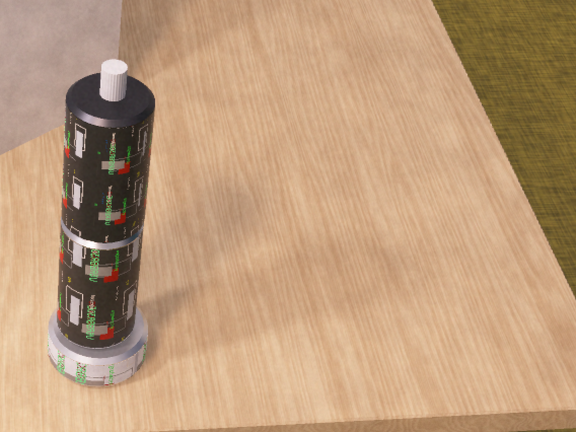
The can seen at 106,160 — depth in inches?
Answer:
Relative to the camera, the can seen at 106,160 sits at a depth of 37.8 inches.
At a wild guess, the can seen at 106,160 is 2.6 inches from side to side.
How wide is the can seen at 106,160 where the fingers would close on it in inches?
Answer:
Measured across, the can seen at 106,160 comes to 2.5 inches.
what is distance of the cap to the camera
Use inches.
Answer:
Seen from the camera, the cap lies at a depth of 37.3 inches.
